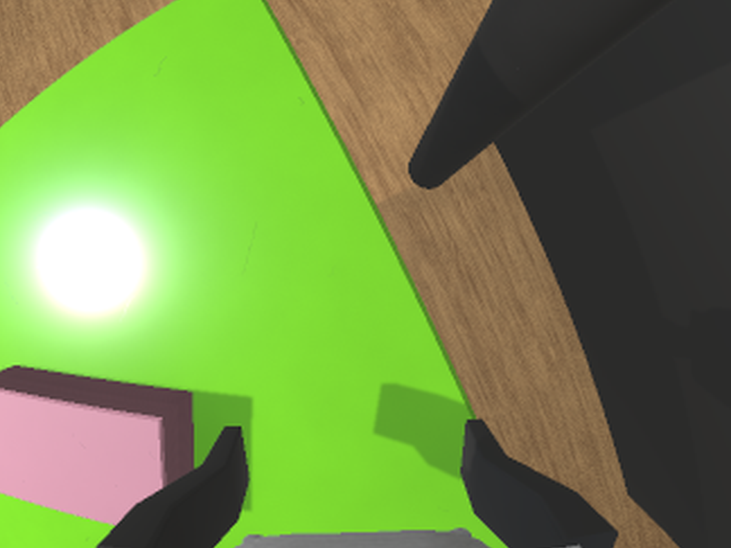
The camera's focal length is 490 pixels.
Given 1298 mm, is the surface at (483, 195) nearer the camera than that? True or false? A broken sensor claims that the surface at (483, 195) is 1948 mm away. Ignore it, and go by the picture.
true
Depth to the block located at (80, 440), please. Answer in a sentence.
Seen from the camera, the block located at (80, 440) lies at a depth of 152 mm.
